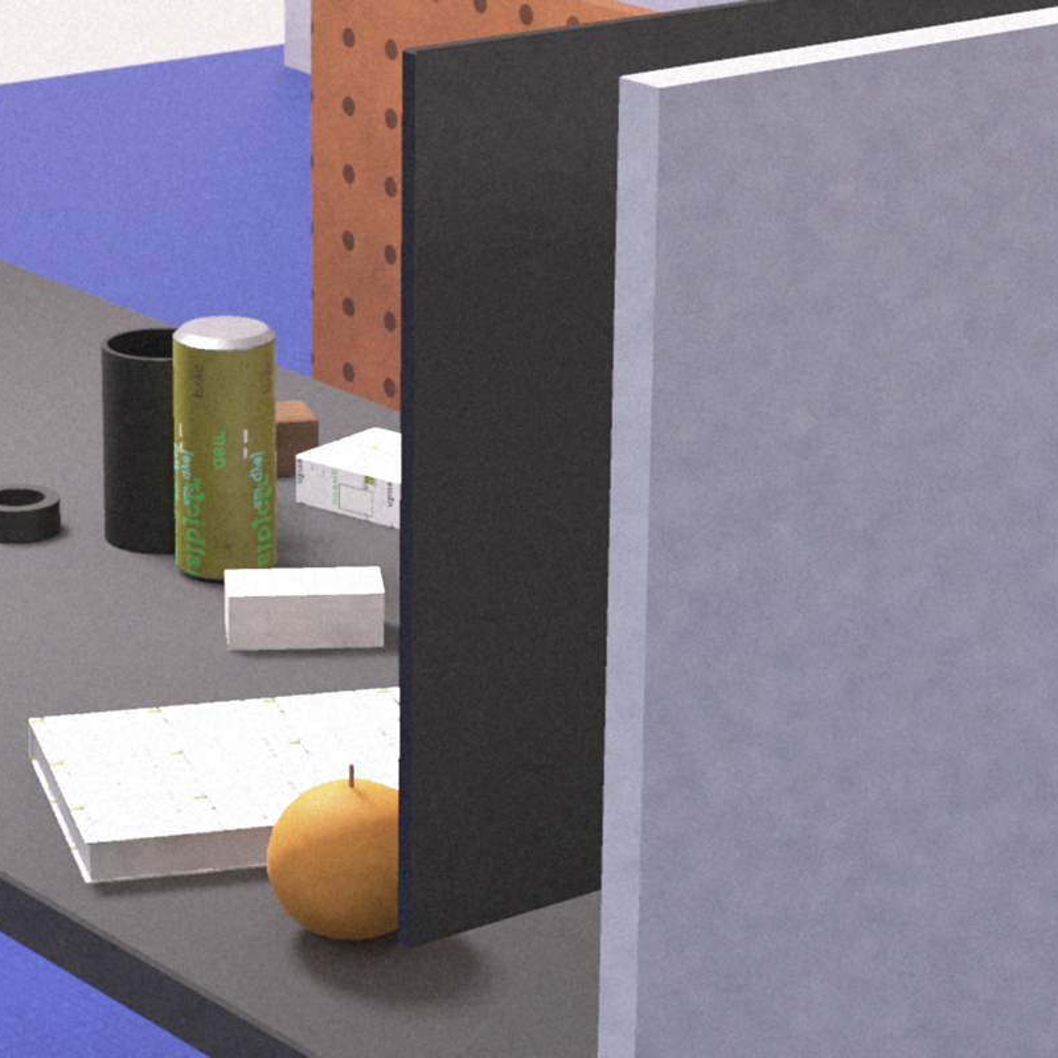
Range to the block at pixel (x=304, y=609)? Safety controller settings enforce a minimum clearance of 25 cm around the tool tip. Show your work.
Actual size: about 7.8 cm
Endpoints: (227, 610), (383, 607)
Size in the image = sqrt((383 - 227)^2 + (610 - 607)^2) = 156 px
Focal length: about 4090 px
Depth = focal length * actual size / size in the image = 4090 * 7.8 / 156 = 204.5 cm
